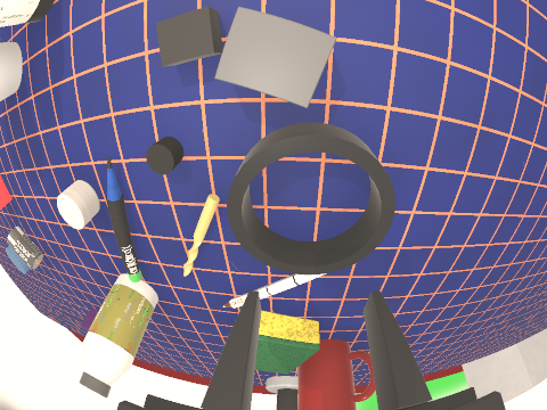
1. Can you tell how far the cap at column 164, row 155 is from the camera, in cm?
12.4
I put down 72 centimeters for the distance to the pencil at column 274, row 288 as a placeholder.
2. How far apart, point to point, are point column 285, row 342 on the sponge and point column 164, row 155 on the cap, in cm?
18.6
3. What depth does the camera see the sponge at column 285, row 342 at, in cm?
19.8
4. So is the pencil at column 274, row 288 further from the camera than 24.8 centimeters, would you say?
no
